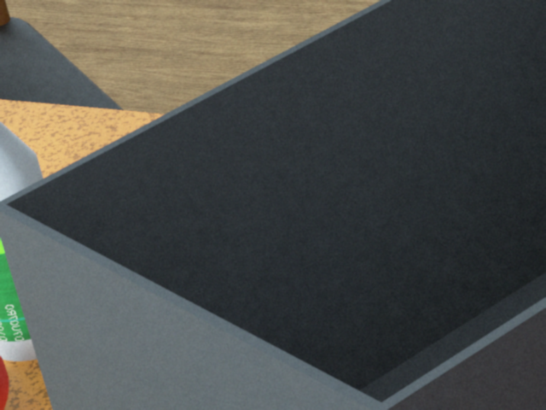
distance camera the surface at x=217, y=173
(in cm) 116.3 centimetres
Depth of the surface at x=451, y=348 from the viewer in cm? 129.1 centimetres
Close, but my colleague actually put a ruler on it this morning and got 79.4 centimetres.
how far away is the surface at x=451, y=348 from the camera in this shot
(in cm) 79.4 centimetres
